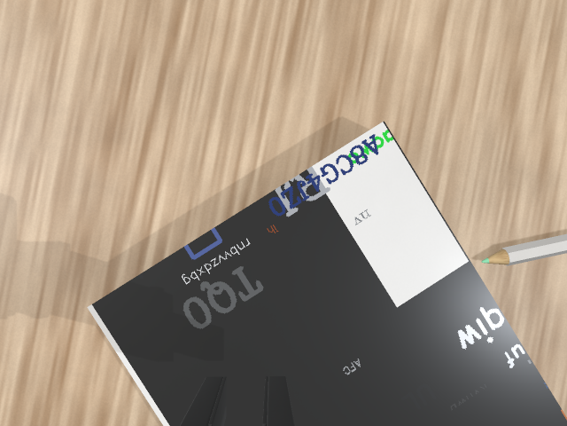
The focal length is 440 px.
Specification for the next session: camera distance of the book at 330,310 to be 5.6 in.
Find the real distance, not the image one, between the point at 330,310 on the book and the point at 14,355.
5.8 in
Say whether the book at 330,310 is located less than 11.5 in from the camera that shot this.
yes
